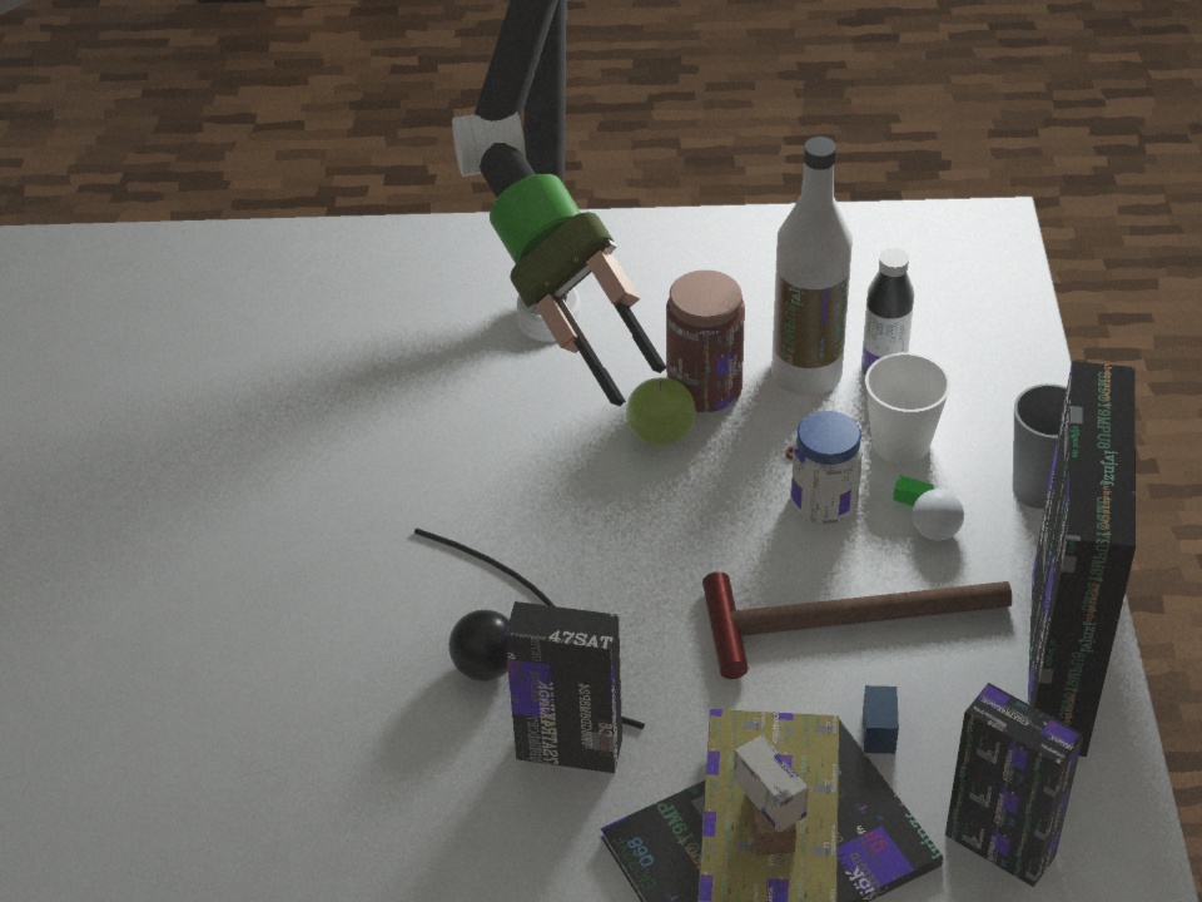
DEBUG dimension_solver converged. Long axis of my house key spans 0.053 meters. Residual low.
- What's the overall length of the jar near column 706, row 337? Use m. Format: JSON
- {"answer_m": 0.15}
